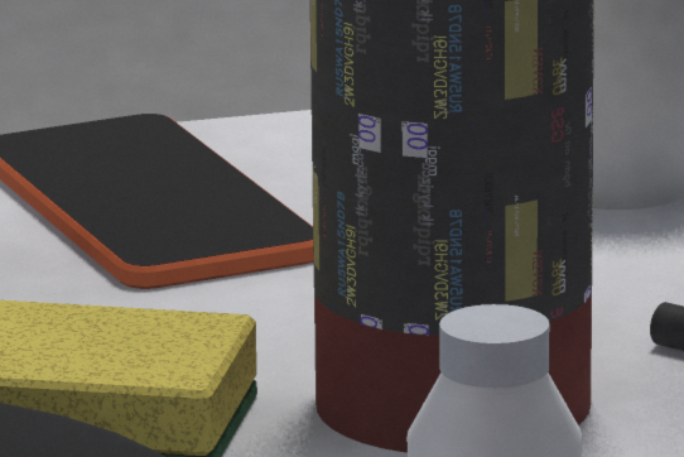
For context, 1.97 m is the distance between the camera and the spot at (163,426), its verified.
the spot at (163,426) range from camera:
1.97 m
